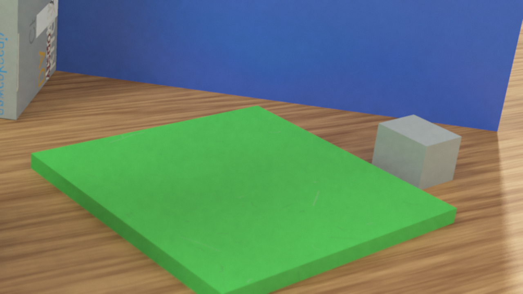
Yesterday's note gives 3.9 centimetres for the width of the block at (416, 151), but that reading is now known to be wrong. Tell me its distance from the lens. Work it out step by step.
Physical size ≈ 3.2 cm
Edge pixels: (377, 133), (454, 169)
Size in pixels = √((454 - 377)² + (169 - 133)²) = 85 px
Focal length ≈ 970 px
Depth = focal length × physical size / size in pixels = 970 × 3.2 / 85 = 36.5 cm
